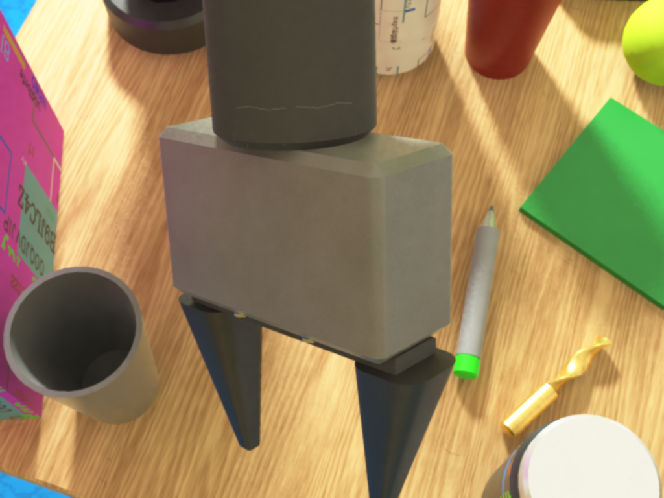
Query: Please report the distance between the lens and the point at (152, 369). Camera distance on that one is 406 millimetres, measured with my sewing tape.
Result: 406 millimetres
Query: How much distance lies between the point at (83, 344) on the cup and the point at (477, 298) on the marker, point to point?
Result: Approximately 190 millimetres
